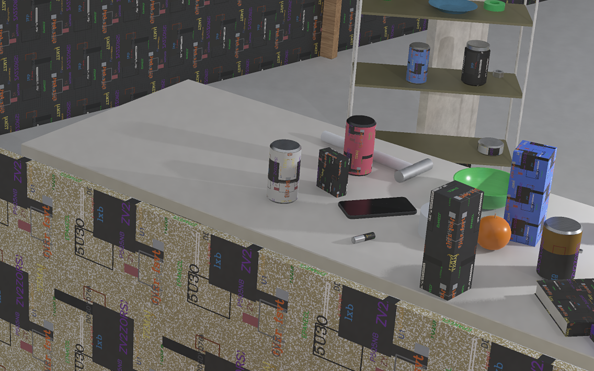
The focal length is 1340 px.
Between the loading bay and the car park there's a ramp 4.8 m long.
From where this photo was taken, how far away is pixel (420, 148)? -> ~4.4 m
